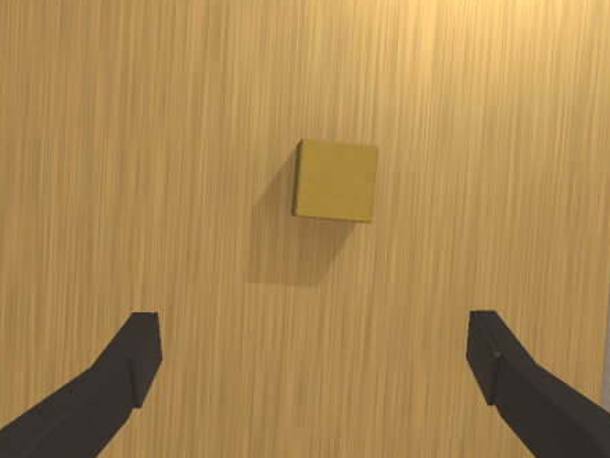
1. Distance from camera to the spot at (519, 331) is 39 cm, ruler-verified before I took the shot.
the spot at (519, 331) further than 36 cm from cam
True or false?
True.
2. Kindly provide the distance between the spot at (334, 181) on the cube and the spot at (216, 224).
About 8.7 cm.
